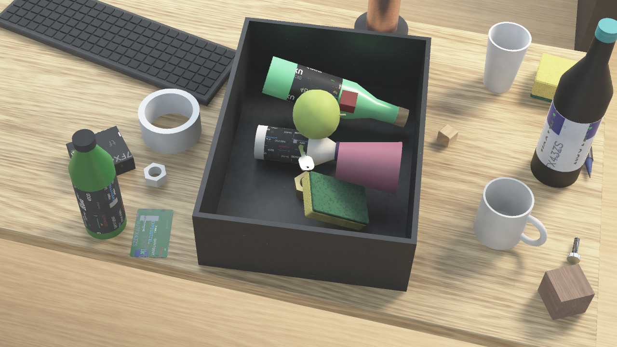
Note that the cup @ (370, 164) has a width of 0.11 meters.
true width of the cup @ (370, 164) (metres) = 0.11
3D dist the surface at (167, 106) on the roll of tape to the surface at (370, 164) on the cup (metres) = 0.45
